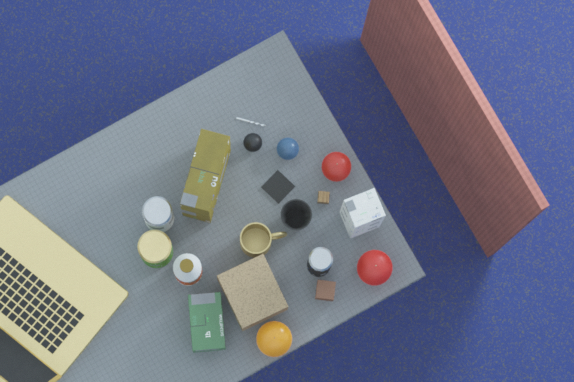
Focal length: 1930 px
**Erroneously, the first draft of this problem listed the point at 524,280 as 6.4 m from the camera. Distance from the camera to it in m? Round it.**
5 m

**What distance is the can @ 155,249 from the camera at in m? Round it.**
4.2 m

